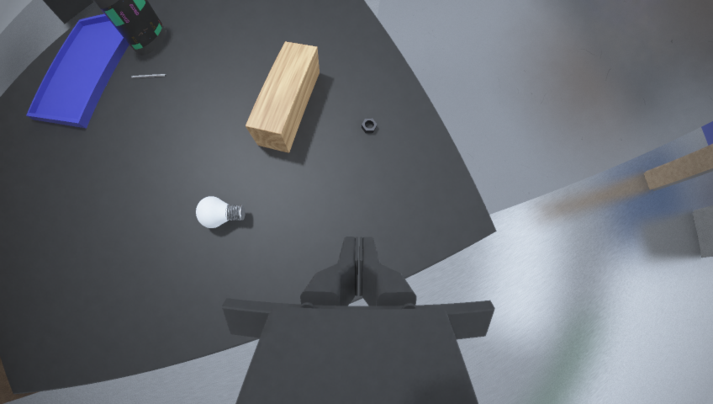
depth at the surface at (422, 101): 289 mm
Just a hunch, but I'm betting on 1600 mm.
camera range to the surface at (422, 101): 289 mm
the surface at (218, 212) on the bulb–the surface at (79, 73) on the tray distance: 377 mm
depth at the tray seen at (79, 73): 276 mm
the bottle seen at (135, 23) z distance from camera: 235 mm
